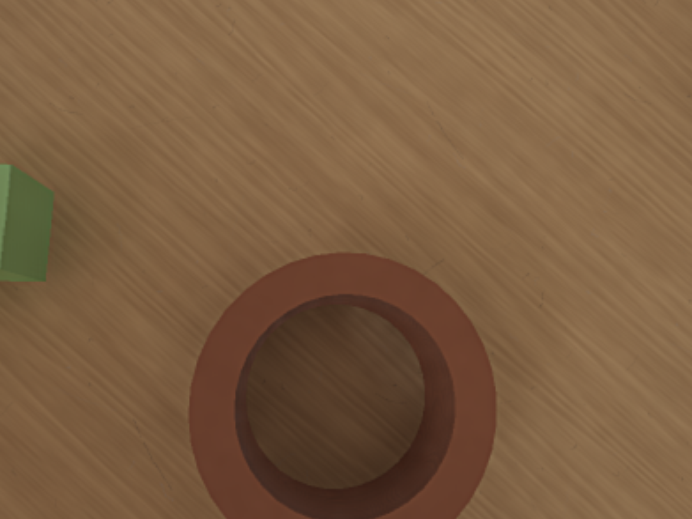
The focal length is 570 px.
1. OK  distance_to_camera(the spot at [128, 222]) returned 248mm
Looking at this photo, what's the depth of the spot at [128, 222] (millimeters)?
Using the given value, 248mm.
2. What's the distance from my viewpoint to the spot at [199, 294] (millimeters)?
246mm.
